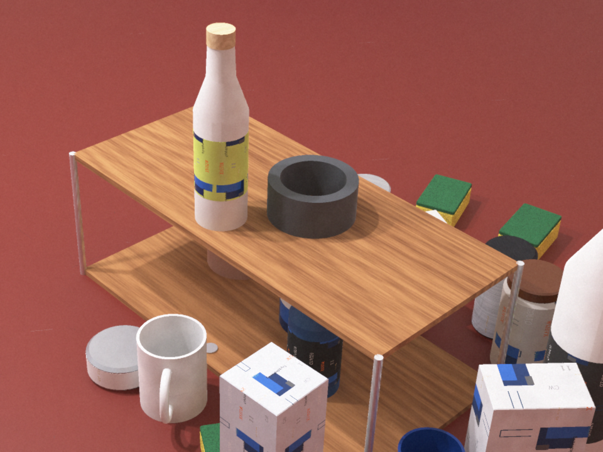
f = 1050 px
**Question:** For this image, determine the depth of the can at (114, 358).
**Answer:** 1223 mm

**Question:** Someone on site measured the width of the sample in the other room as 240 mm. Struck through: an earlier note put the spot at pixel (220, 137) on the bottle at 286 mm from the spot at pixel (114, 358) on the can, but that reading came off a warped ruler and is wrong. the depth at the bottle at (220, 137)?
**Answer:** 1114 mm

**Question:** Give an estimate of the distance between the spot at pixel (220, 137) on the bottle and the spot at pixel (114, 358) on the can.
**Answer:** 301 mm

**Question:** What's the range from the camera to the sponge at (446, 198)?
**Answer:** 1542 mm

